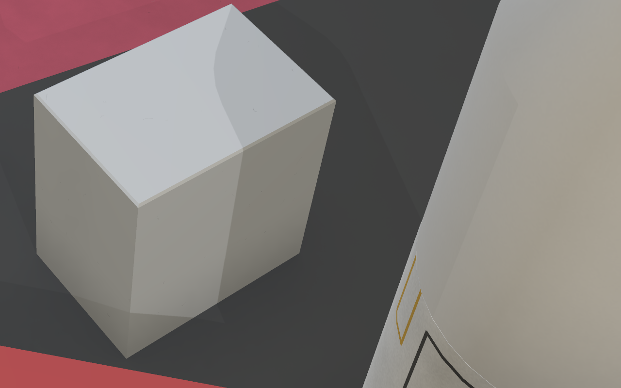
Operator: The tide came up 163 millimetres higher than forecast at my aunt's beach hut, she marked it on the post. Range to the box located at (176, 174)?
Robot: 416 millimetres
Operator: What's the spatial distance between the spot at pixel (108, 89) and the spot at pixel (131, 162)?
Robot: 33 millimetres
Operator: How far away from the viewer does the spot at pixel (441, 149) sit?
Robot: 569 millimetres
